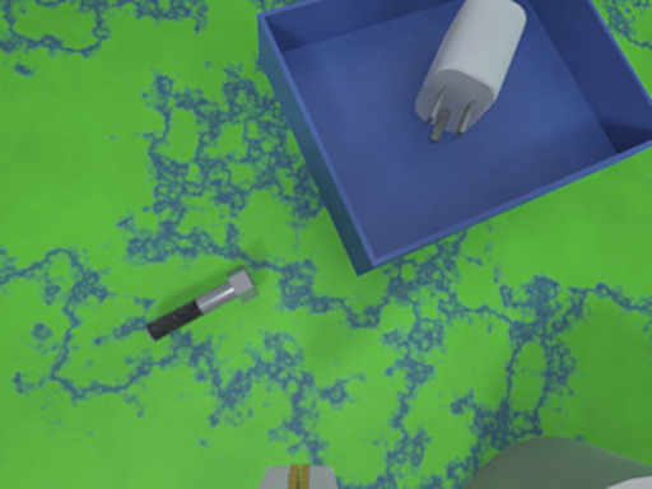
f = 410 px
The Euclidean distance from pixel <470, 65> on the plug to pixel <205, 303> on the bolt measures 0.133 meters.
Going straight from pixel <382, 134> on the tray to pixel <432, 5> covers 0.075 meters.
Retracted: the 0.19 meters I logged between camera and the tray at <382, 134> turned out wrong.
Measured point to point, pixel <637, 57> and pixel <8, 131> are 0.305 meters apart.
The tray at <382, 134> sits 0.184 meters from the camera.
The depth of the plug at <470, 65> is 0.152 meters.
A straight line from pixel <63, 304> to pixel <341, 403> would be 0.114 meters long.
